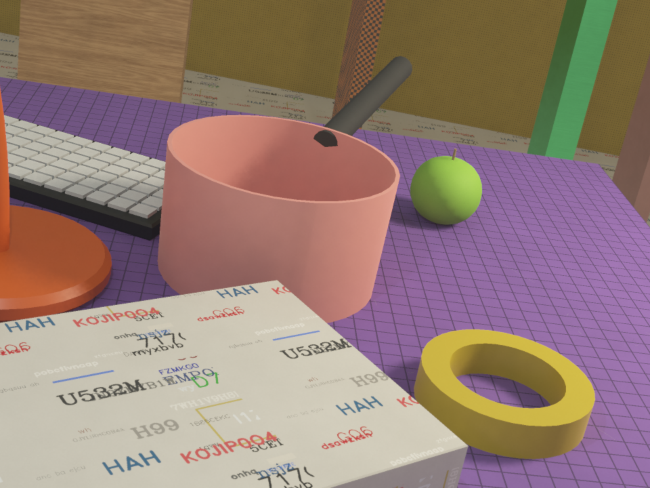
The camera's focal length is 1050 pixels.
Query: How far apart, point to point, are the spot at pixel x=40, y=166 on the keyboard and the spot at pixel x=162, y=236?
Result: 17cm
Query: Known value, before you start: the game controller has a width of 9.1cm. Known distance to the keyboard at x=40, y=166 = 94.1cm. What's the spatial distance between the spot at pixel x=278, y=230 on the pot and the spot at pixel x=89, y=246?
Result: 16cm
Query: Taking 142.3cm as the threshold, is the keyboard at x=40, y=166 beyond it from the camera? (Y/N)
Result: N
